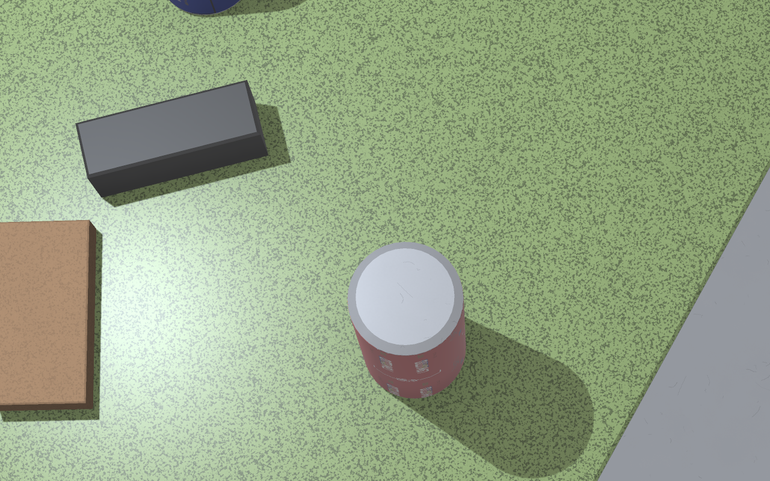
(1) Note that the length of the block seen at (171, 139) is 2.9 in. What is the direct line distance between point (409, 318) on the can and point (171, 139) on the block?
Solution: Straight line: 6 in.
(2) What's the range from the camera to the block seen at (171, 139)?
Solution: 32.5 in.
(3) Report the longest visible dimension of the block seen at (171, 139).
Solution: It's 2.9 in.
